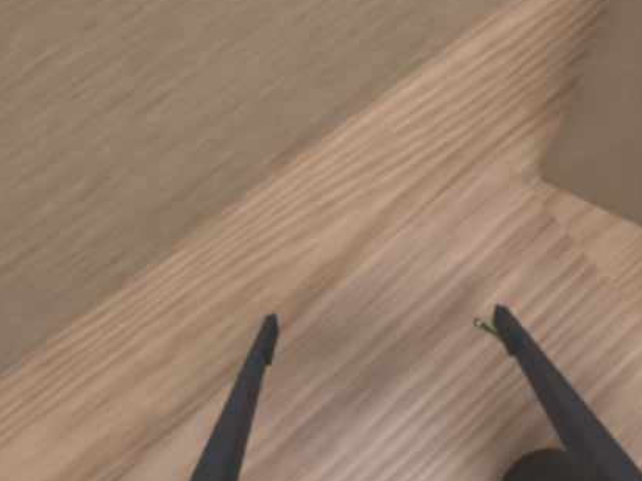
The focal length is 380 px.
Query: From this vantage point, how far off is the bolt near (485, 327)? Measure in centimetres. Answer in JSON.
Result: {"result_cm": 18.4}
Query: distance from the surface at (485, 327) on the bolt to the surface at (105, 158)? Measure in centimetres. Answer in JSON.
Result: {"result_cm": 112.1}
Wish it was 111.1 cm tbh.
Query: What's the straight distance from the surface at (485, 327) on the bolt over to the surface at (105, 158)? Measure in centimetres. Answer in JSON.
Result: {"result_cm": 112.1}
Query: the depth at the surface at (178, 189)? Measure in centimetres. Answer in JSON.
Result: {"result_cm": 105.2}
